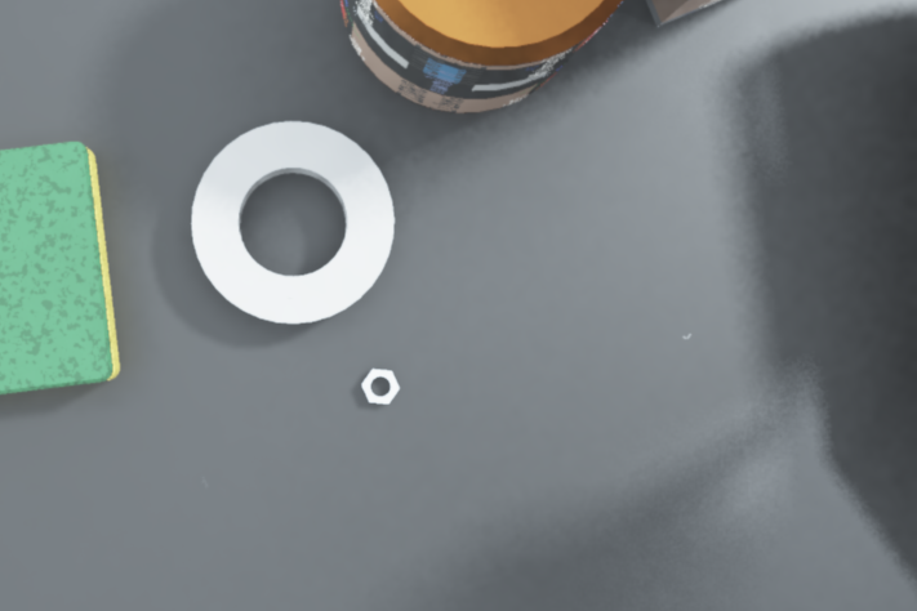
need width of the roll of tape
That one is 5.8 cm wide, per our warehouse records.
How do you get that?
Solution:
True span = 5.8 cm, as given
So the width is 5.8 cm.
